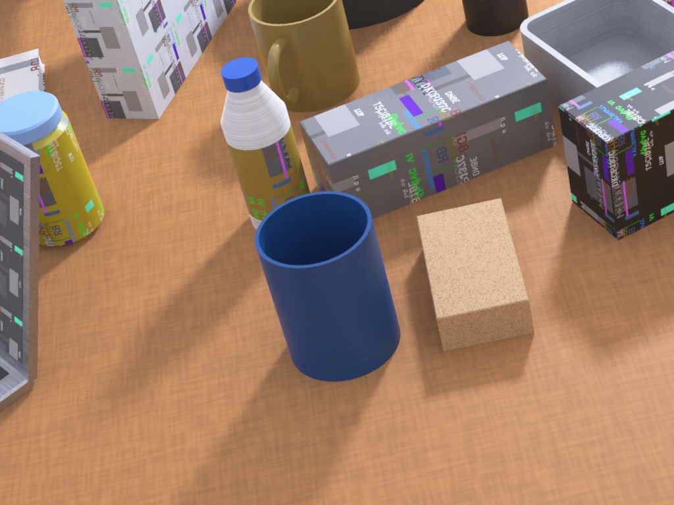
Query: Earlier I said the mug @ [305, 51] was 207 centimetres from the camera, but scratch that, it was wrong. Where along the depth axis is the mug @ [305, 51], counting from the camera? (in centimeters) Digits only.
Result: 134
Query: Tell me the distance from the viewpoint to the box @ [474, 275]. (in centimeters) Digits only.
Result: 111
